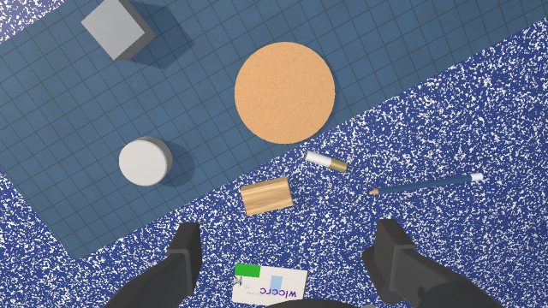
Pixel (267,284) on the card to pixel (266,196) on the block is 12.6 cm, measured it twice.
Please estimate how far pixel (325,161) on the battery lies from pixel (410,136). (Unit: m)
0.098 meters.

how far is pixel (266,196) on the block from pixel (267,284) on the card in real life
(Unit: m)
0.126 meters.

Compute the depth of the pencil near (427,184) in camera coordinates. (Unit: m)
0.363 meters.

